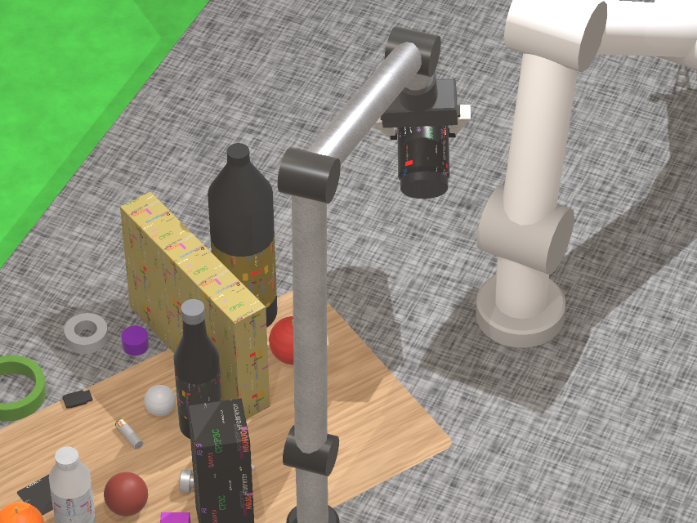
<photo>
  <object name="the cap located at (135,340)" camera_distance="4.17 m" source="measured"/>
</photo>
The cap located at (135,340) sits 4.17 m from the camera.
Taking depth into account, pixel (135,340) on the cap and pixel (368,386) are 0.4 m apart.
